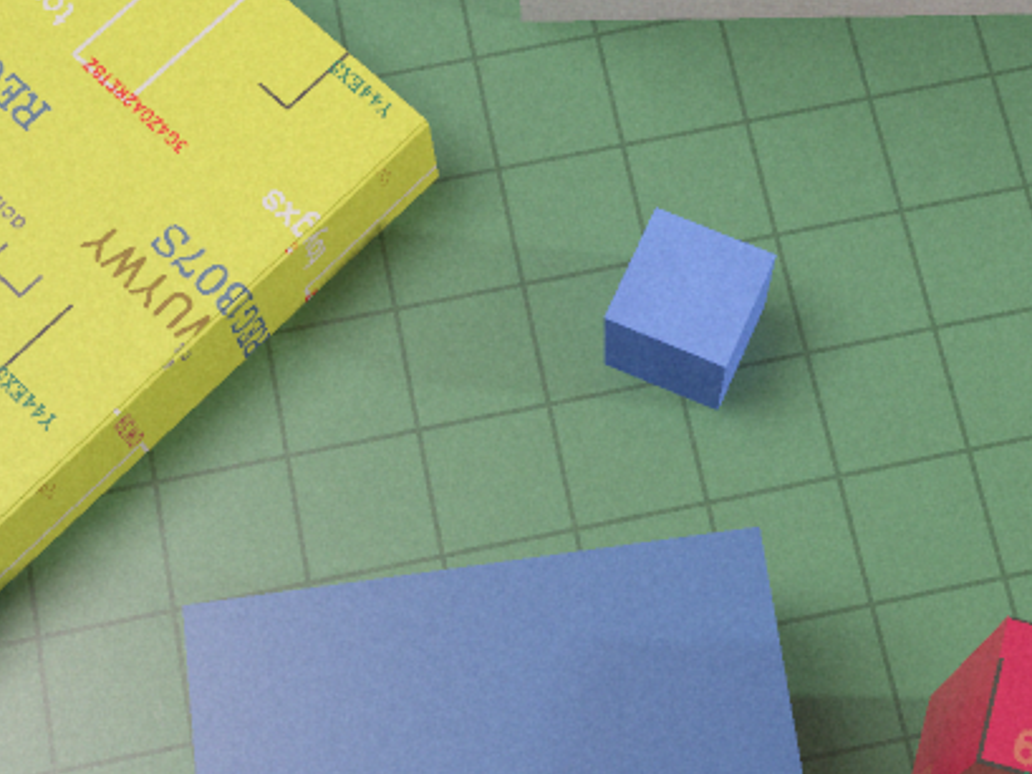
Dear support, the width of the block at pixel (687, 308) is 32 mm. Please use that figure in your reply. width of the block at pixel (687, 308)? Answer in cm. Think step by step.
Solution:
Actual size: about 3.2 cm, as given
There's nothing to calculate: the width is 3.2 cm.
